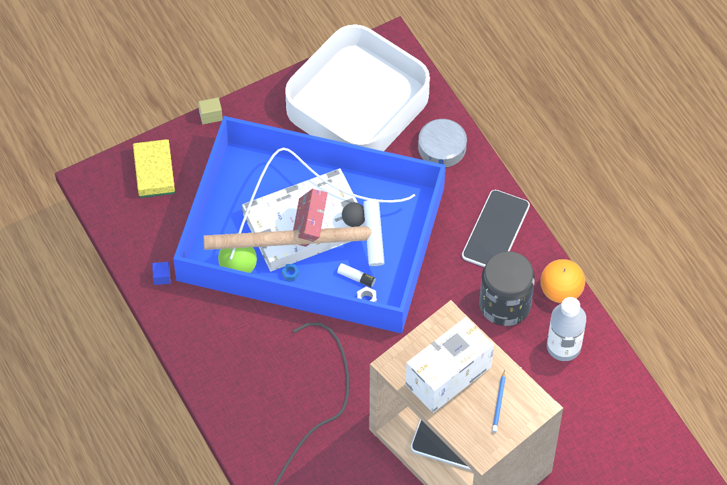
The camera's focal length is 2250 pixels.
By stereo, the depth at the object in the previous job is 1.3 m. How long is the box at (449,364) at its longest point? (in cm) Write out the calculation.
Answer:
Distance from the camera ≈ 345.8 cm
Edges: (413, 392), (484, 336)
Size in pixels = sqrt((484 - 413)^2 + (392 - 336)^2) = 90 px
Physical size = distance from the camera * size in pixels / focal length = 345.8 * 90 / 2250 = 13.8 cm
